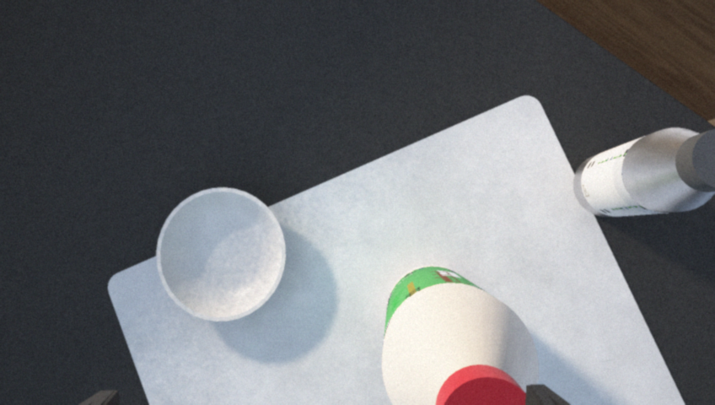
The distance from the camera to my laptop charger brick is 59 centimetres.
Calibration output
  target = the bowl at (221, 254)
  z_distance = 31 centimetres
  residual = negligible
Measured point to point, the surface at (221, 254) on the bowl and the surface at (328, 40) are 16.8 centimetres apart.
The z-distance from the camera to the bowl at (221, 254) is 31 centimetres.
